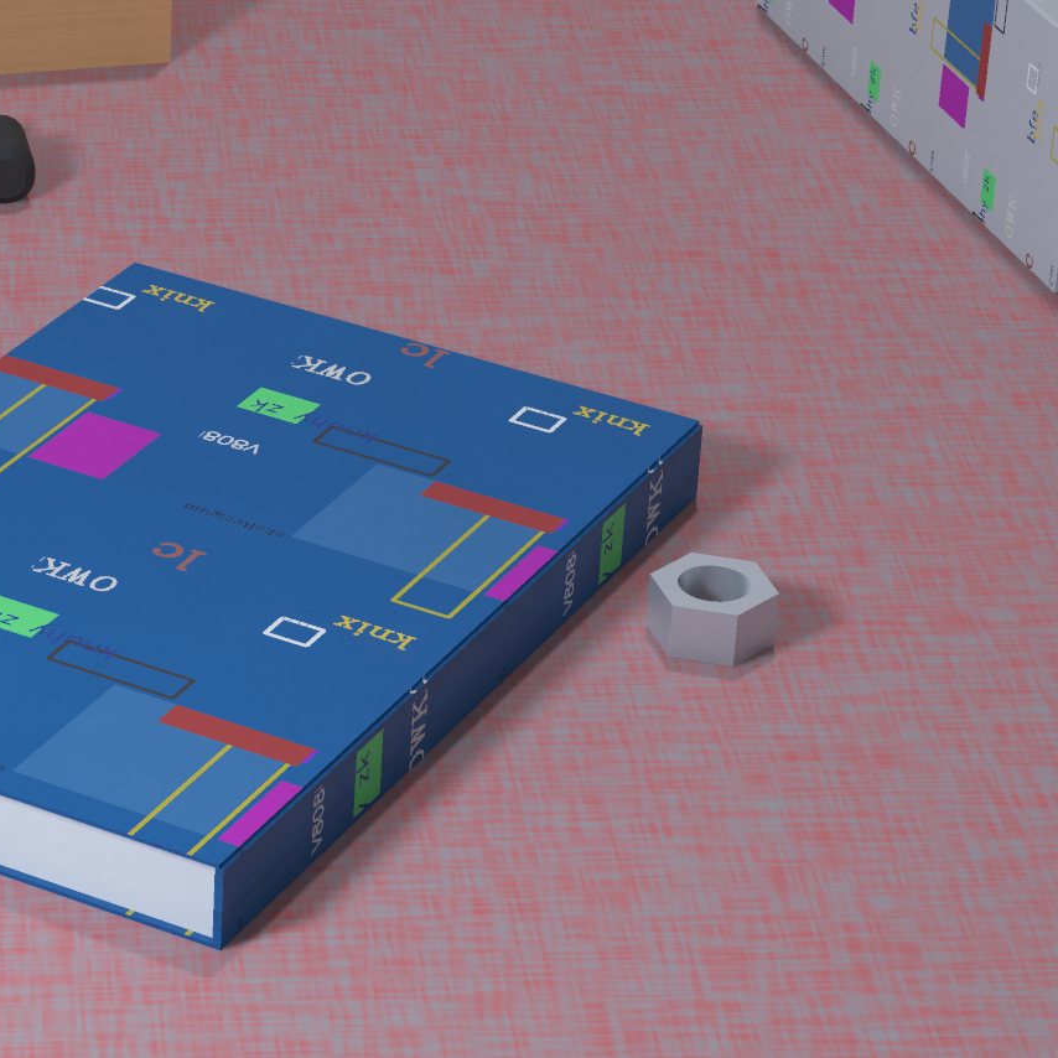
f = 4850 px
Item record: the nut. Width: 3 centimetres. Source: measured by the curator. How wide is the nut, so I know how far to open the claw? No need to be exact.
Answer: 3 centimetres
